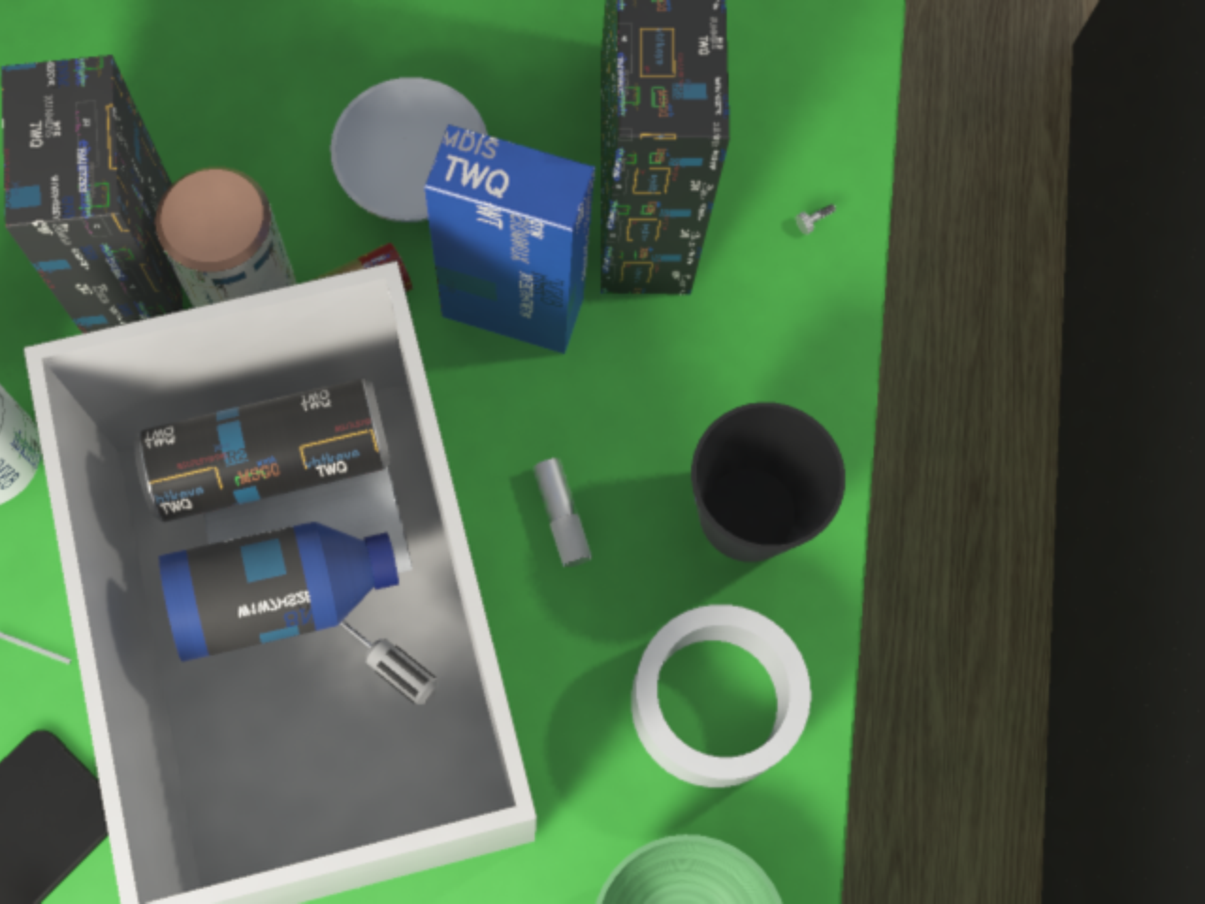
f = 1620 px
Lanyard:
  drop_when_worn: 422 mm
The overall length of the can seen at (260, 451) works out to 133 mm.
